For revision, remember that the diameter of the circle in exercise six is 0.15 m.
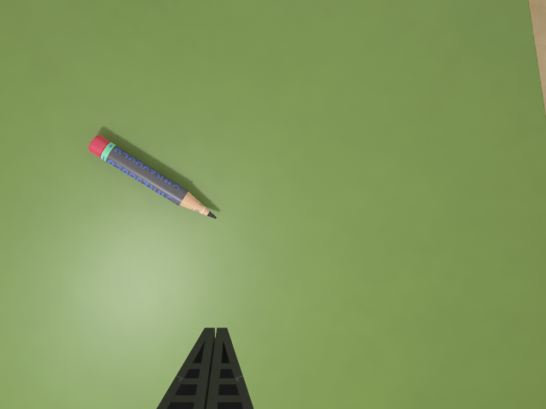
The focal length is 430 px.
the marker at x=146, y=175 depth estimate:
0.396 m
